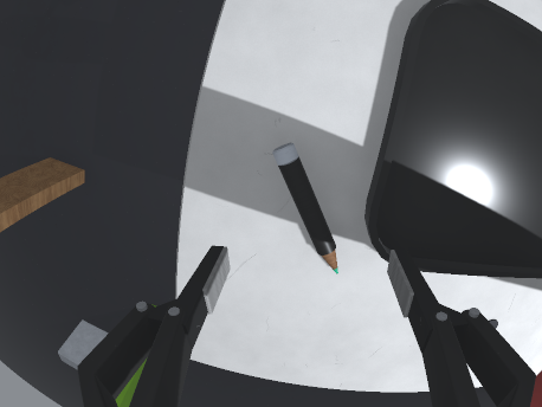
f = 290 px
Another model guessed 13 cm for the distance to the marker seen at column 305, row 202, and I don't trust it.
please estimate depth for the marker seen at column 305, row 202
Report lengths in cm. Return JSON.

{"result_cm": 17.9}

